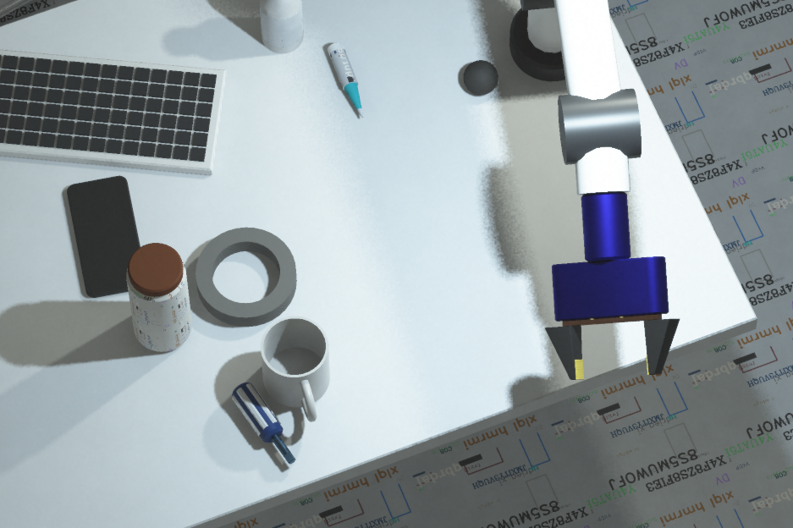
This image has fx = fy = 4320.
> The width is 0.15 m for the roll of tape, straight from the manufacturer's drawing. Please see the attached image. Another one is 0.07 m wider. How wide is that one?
0.22 m
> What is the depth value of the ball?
6.56 m
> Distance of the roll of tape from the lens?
6.46 m
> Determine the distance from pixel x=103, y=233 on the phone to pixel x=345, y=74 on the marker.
0.45 m
